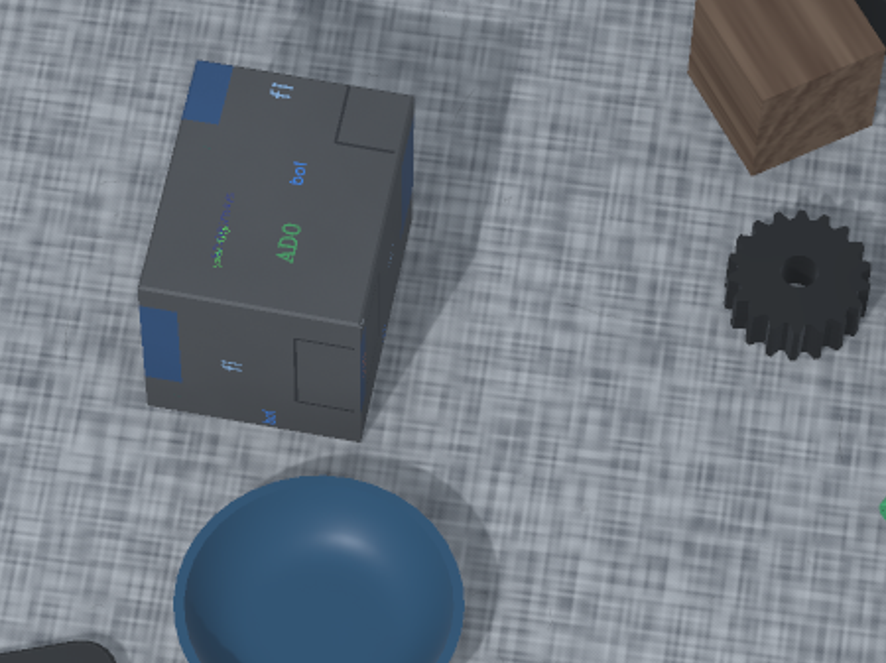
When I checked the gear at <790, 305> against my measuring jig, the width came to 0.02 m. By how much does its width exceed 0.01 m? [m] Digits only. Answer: 0.01
